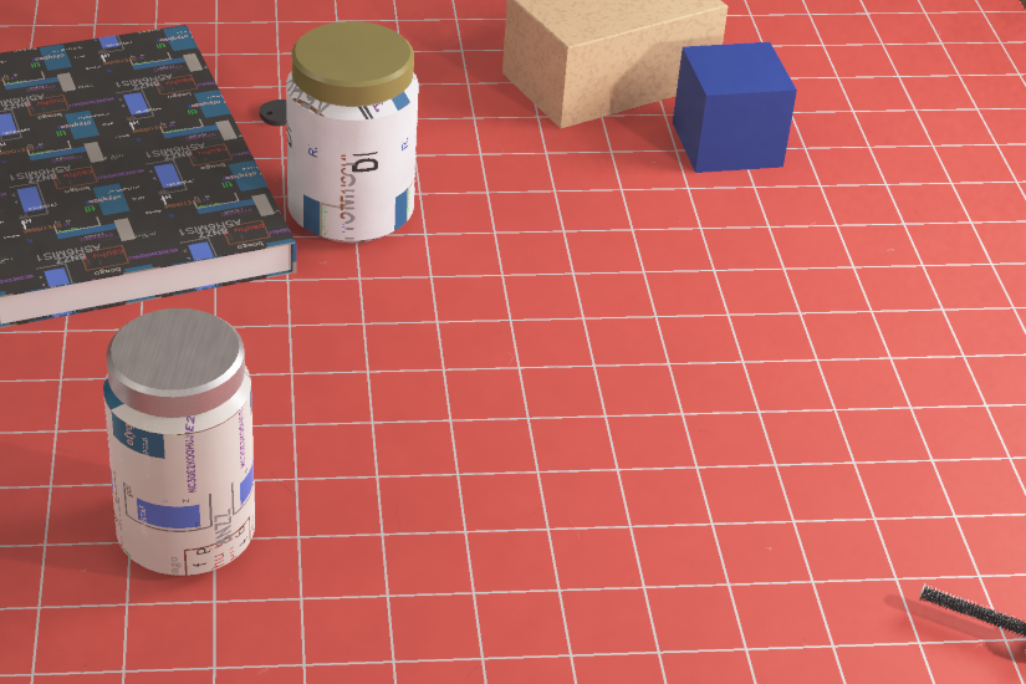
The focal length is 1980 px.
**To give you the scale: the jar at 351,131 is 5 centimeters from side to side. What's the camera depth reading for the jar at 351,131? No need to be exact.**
The depth is 76 centimeters.

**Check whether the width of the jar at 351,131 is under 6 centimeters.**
yes

